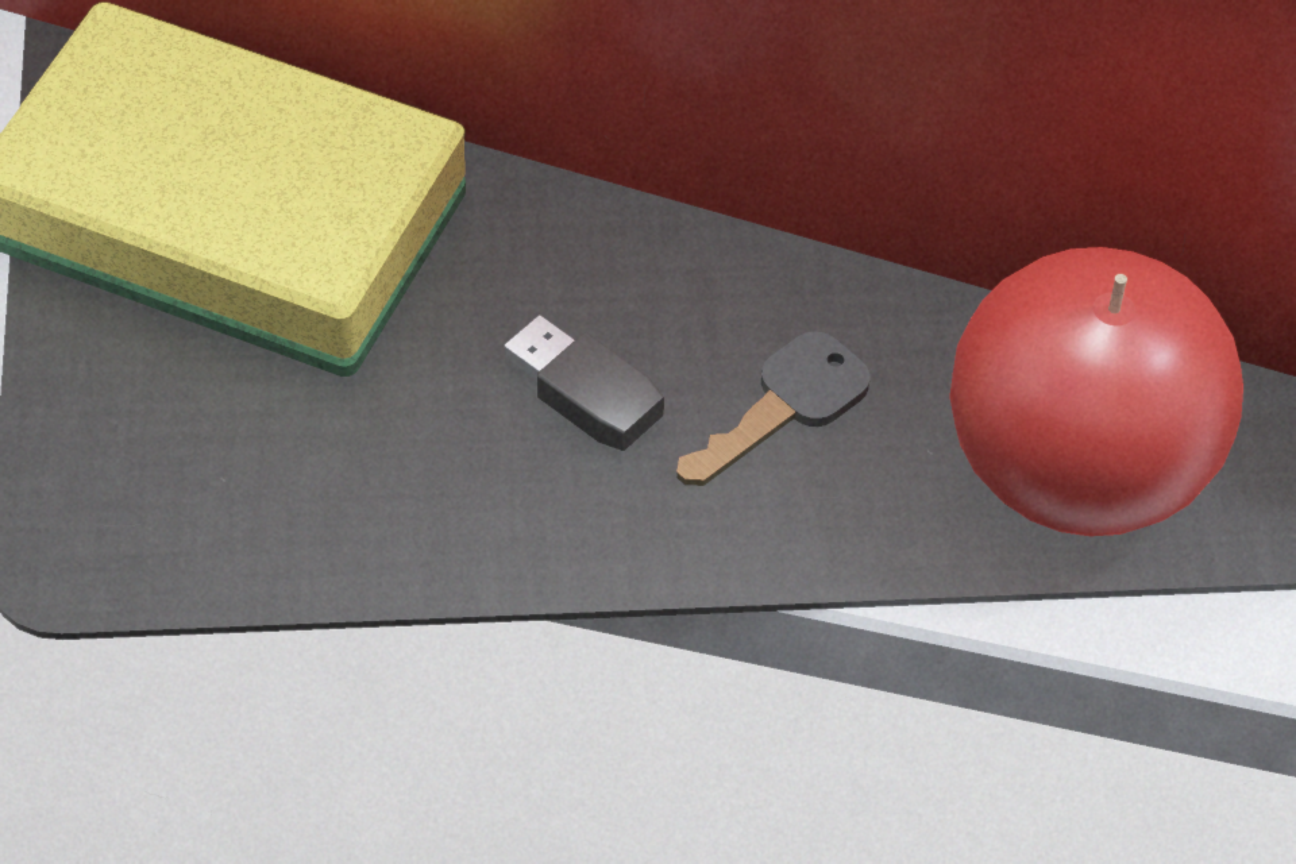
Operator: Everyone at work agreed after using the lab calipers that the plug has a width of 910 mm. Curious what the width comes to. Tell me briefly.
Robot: It looks closer to 18 mm, so I'd double-check that 910 mm.
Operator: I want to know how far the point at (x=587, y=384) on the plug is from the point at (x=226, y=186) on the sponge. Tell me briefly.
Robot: About 95 mm.
